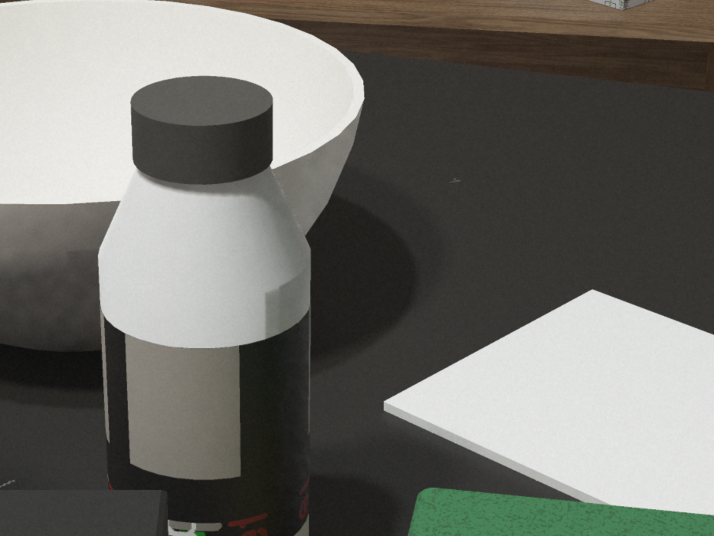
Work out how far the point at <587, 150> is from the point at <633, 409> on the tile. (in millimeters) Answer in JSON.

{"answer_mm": 193}

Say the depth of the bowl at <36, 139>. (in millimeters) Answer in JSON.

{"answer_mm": 625}

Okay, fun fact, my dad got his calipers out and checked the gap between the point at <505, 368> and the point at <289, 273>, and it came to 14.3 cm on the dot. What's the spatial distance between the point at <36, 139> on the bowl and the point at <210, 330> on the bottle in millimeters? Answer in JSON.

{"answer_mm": 240}

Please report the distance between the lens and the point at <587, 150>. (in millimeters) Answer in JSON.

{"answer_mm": 692}

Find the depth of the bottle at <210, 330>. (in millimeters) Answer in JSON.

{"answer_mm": 402}

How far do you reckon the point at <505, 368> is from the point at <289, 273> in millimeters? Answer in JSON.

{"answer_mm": 143}

